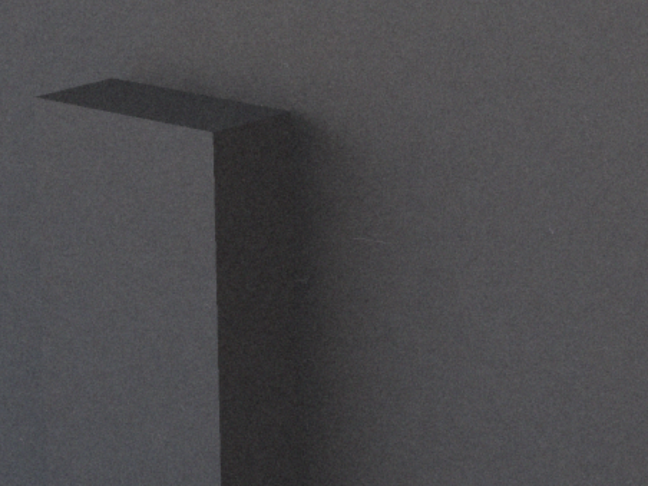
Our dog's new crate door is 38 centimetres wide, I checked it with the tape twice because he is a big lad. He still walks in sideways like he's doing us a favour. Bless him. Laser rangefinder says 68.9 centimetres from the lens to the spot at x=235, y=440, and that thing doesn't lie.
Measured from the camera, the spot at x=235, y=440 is 68.9 centimetres away.
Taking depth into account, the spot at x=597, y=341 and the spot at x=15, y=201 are 17.3 centimetres apart.
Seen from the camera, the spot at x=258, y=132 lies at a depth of 67.8 centimetres.
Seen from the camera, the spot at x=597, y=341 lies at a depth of 64.3 centimetres.
